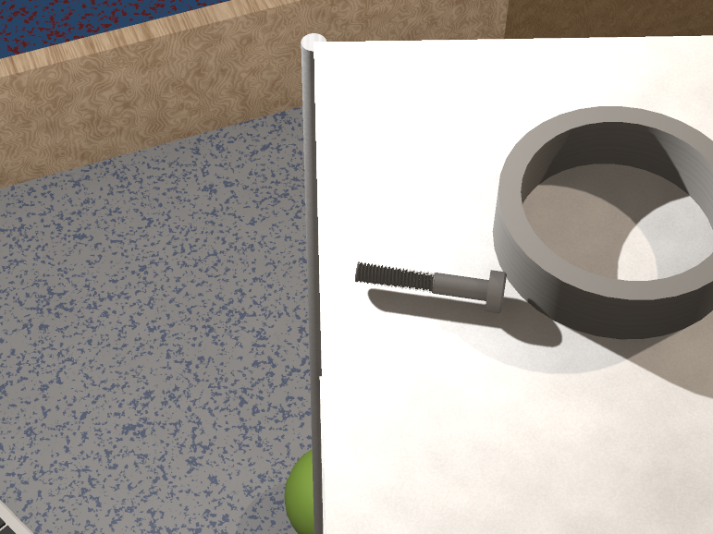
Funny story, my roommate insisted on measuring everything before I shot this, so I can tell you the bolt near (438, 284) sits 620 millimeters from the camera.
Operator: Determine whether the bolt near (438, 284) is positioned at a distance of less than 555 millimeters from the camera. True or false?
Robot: False.
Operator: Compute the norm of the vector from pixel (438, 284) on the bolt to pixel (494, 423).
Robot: 65 millimeters.
